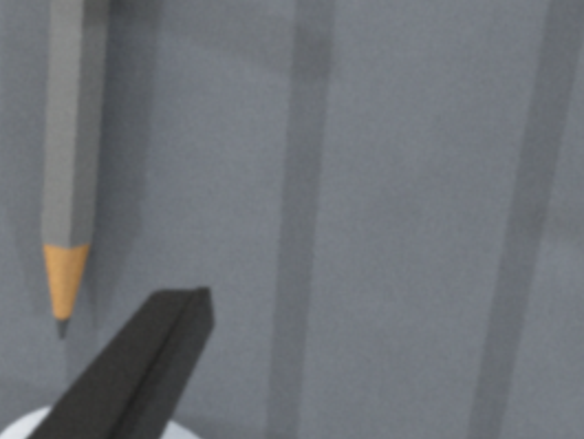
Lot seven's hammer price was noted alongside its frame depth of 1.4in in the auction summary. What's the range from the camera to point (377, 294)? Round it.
6in.
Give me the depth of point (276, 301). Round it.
6in.
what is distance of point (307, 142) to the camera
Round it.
5in.
